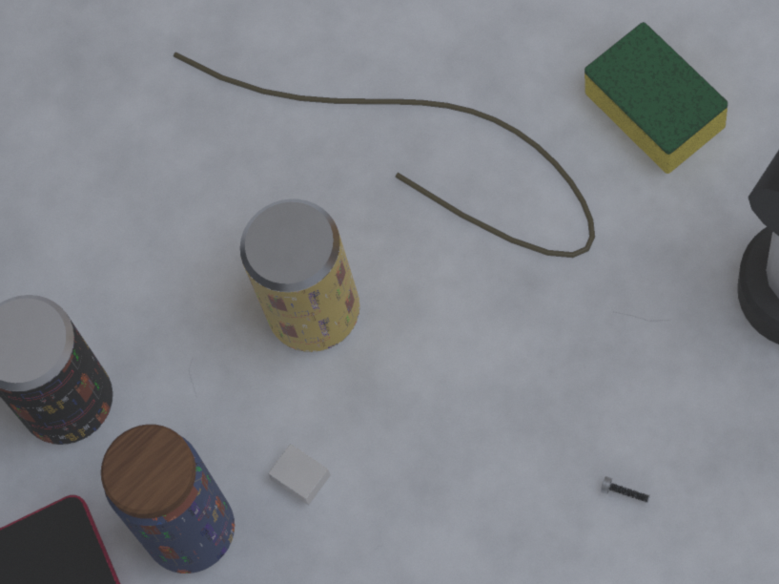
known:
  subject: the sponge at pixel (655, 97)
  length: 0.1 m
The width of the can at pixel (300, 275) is 0.07 m.
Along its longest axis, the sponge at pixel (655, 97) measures 0.1 m.
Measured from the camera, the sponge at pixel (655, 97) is 1.5 m away.
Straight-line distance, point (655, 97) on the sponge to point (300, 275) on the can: 0.31 m.
